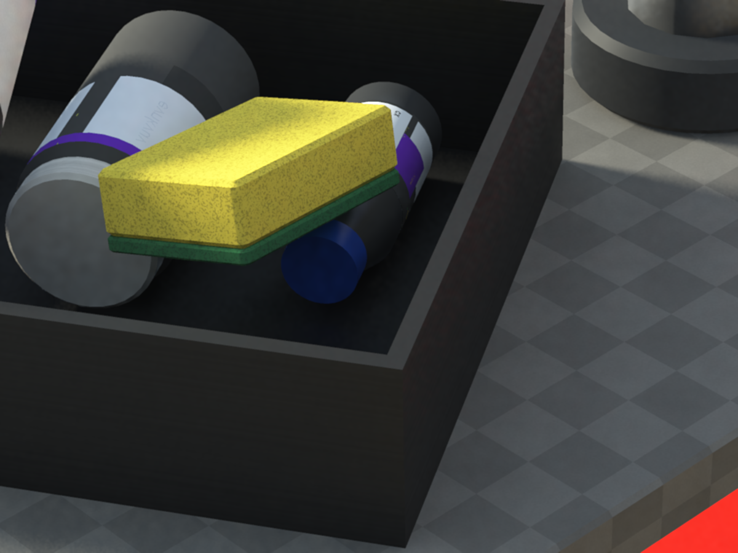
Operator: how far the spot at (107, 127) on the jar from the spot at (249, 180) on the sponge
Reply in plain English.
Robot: Taking depth into account, the spot at (107, 127) on the jar and the spot at (249, 180) on the sponge are 104 mm apart.
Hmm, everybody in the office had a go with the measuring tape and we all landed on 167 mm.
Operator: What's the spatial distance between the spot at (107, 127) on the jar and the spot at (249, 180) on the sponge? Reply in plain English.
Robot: The spot at (107, 127) on the jar and the spot at (249, 180) on the sponge are 167 mm apart.
